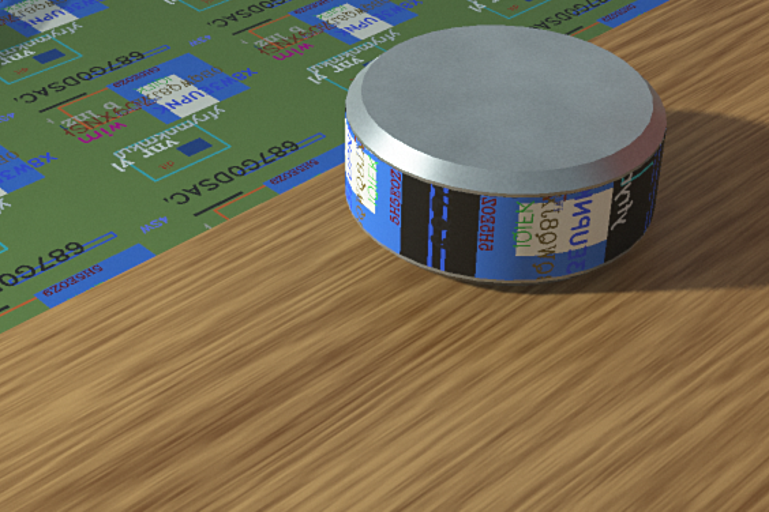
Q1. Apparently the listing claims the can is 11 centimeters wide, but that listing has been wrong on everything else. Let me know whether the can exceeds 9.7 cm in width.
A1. No

